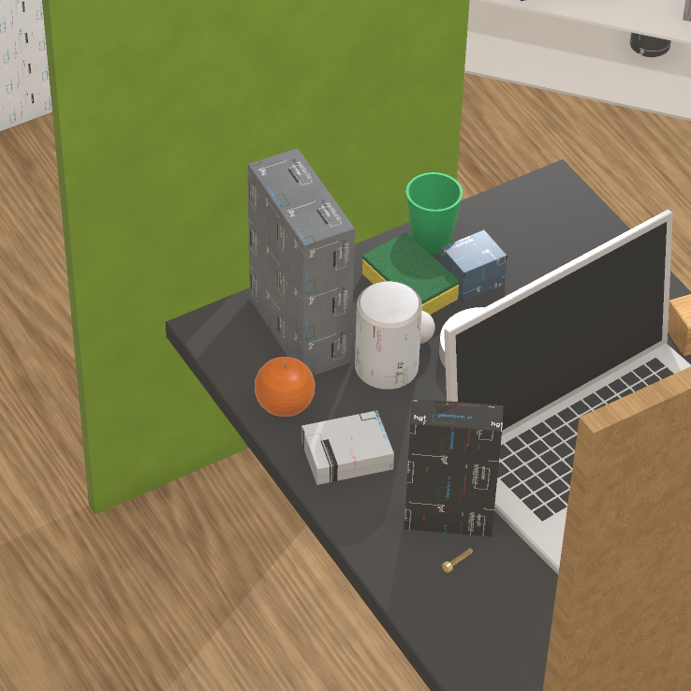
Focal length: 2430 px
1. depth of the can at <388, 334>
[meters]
2.74 m
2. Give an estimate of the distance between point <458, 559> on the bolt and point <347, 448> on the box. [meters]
0.18 m
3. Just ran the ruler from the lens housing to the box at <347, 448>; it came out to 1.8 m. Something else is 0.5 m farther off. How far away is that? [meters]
2.3 m
